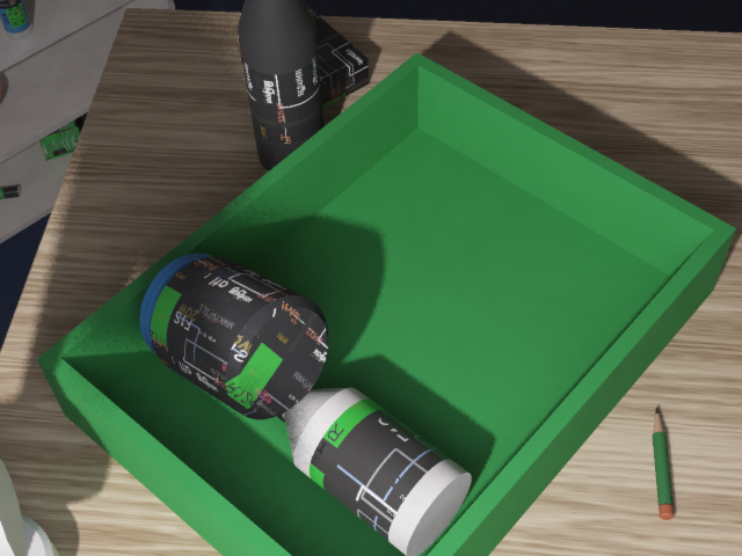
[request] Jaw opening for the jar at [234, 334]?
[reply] 8.2 centimeters
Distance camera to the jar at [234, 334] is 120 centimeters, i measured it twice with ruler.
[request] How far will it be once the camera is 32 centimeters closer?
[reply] 88 centimeters
